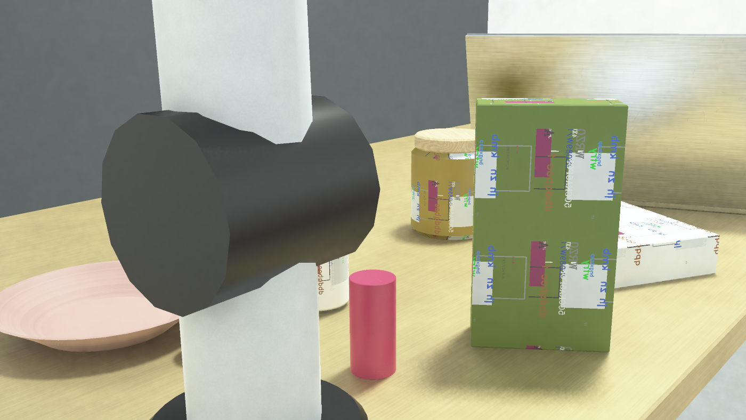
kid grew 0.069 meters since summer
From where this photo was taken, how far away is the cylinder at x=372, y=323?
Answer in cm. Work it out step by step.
Actual size ≈ 7.1 cm
Edges: (372, 269), (372, 379)
Size in the image = 379 - 269 = 110 px
Focal length ≈ 760 px
Depth = focal length · actual size / size in the image = 760 · 7.1 / 110 = 49.1 cm
